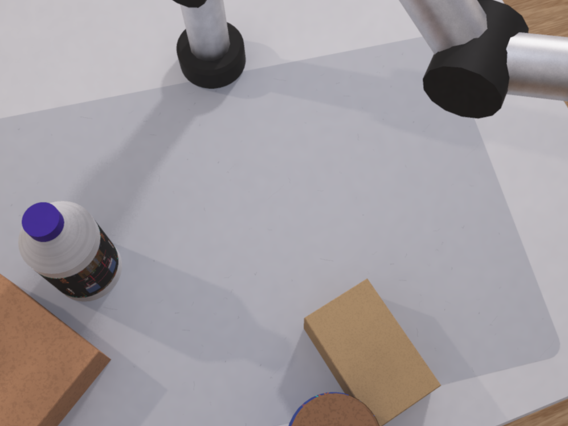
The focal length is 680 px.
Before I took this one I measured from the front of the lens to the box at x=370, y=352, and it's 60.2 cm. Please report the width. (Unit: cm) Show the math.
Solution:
Depth ≈ 60.2 cm (given)
Edge pixels: (335, 377), (402, 331)
Size in pixels = √((402 - 335)² + (377 - 331)²) = 81 px
Real size = depth × size in pixels / focal length = 60.2 × 81 / 680 = 7.2 cm
